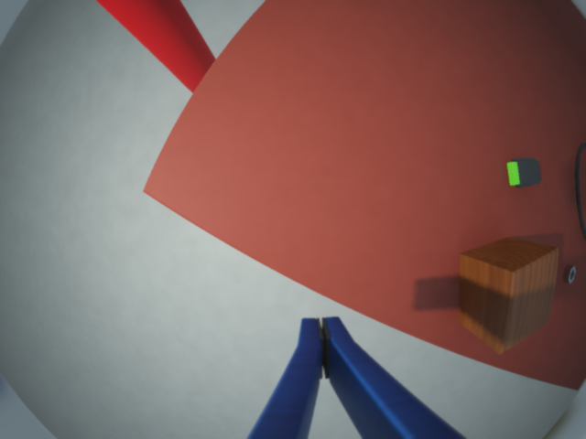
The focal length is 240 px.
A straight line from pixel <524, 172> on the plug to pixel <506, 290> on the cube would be 0.112 m long.
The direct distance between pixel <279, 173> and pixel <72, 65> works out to 1.577 m.
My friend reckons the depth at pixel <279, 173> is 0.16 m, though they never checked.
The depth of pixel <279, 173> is 0.145 m.
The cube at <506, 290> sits 0.095 m from the camera.
